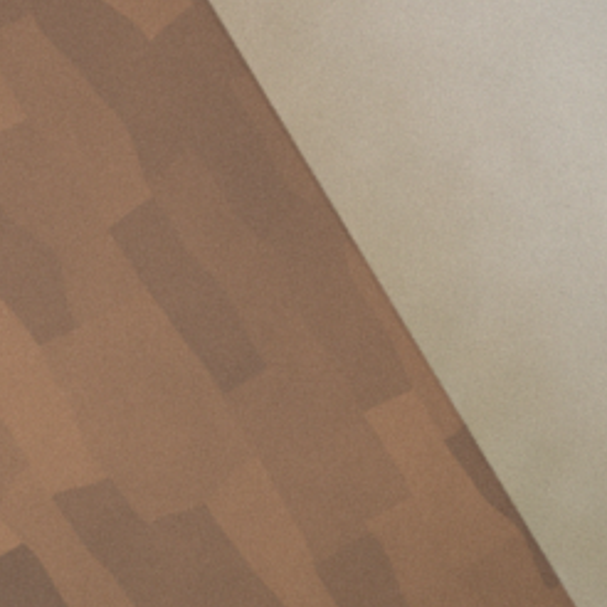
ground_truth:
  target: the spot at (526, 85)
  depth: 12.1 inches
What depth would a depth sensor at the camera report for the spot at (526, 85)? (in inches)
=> It's 12.1 inches away.
